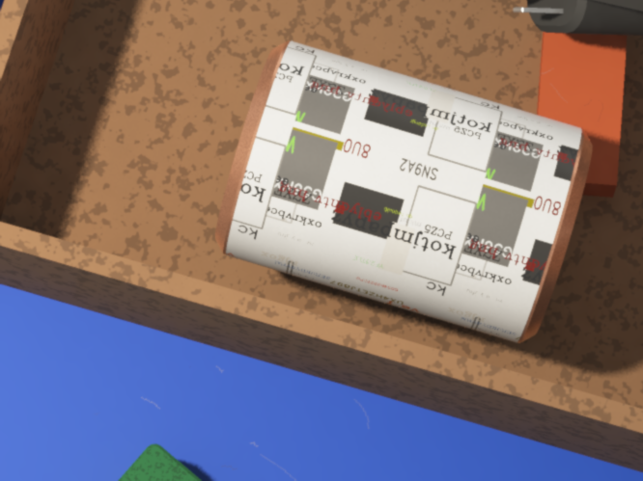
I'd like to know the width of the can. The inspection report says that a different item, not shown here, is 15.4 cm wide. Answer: 7.3 cm
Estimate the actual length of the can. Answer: It measures roughly 10.9 cm.
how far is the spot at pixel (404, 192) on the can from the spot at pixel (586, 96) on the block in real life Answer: ~10.5 cm
